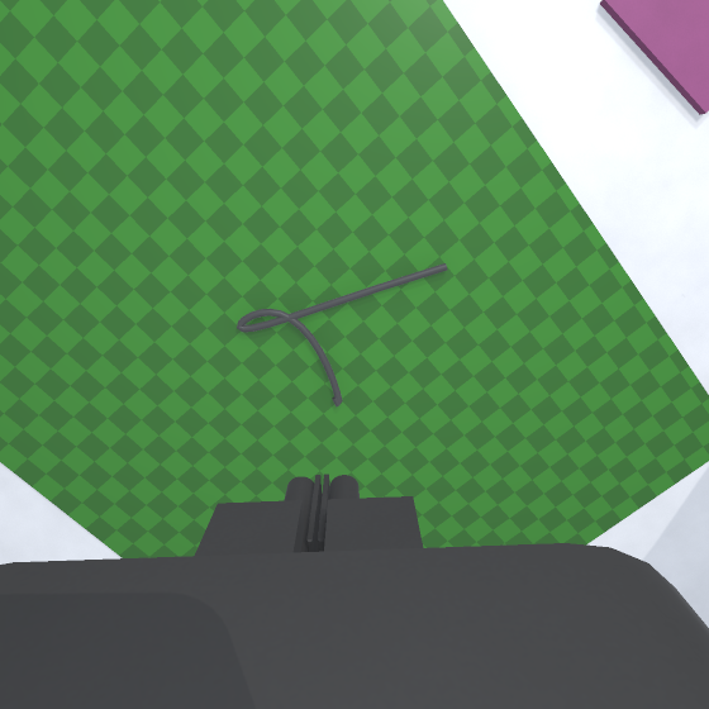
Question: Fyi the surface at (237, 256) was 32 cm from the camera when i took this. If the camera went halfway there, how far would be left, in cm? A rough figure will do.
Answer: 16 cm.

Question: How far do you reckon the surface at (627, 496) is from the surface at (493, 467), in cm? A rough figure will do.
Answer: Approximately 11 cm.

